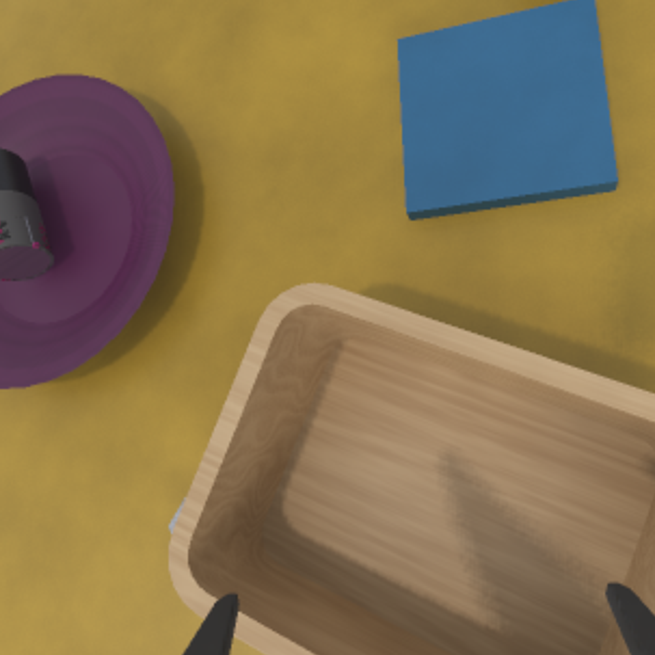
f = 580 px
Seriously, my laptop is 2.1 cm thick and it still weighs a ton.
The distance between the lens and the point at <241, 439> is 21.1 cm.
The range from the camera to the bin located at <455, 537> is 22.6 cm.
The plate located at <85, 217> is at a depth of 32.4 cm.
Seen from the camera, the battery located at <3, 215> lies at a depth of 30 cm.
